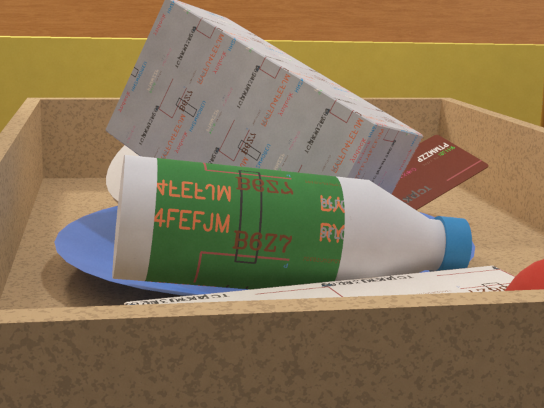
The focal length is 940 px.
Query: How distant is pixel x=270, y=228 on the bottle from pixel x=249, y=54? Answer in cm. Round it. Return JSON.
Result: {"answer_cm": 15}
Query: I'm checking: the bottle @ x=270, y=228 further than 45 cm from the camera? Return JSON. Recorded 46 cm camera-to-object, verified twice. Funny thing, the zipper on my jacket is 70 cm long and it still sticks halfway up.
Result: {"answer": true}
